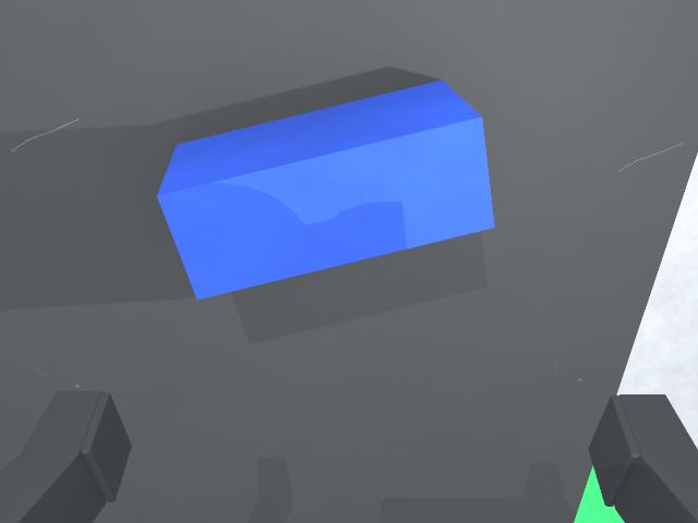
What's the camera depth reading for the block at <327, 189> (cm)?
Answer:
Its depth is about 20.6 cm.
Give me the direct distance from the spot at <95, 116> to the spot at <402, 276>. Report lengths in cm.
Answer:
Straight line: 13.9 cm.
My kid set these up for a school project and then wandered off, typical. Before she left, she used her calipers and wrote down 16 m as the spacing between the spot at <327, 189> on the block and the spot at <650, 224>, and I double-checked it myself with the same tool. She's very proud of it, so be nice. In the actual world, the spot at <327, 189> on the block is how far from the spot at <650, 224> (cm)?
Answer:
I think there's been a mix-up: it looks like 16.2 cm, not 16 m.
